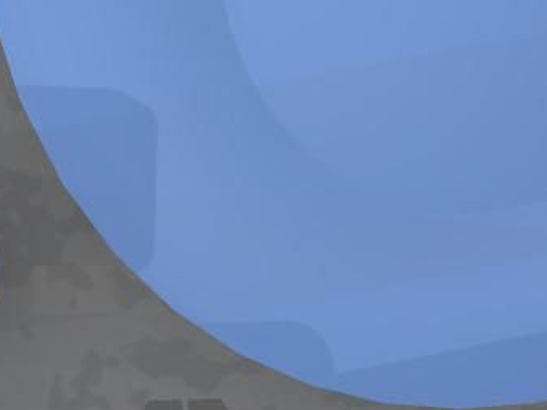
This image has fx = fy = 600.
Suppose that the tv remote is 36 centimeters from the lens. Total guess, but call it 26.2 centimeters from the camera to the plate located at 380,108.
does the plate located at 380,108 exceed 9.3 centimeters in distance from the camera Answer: yes
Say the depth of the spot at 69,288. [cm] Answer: 14.3
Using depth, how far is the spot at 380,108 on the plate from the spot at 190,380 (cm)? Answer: 8.2
